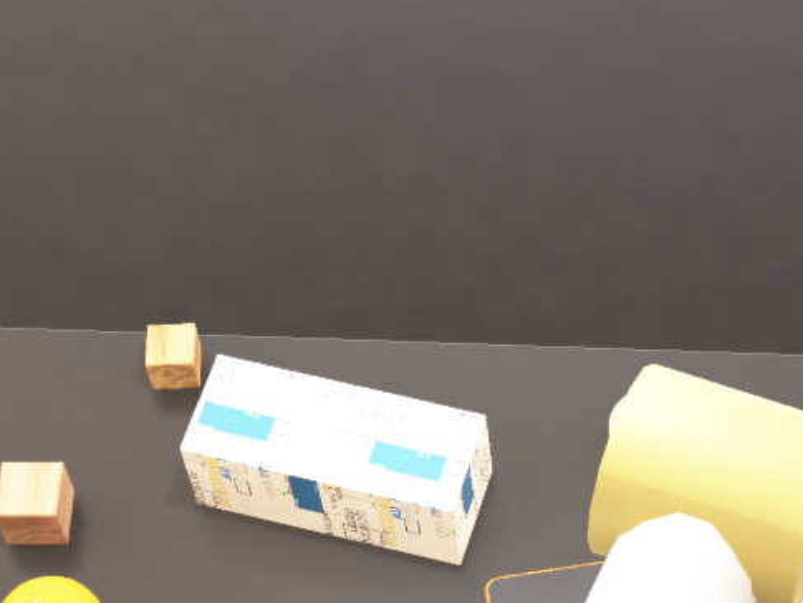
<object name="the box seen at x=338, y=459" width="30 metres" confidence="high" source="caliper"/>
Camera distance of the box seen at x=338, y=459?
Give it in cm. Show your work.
30 metres can't be right, so I'll go by the picture.
Real size ≈ 10.1 cm
Edges: (319, 530), (353, 387)
Size in the image = √((353 − 319)² + (530 − 387)²) = 147 px
Focal length ≈ 2700 px
Depth = focal length × real size ÷ size in the image = 2700 × 10.1 ÷ 147 = 185.5 cm
